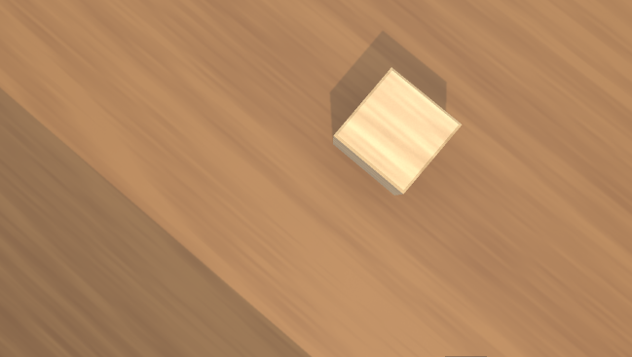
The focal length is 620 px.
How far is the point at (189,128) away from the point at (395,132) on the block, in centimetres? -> 12.1 cm
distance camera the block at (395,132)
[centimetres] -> 30.3 cm
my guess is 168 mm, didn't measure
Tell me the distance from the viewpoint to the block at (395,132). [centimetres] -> 30.3 cm
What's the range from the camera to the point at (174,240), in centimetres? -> 34.8 cm
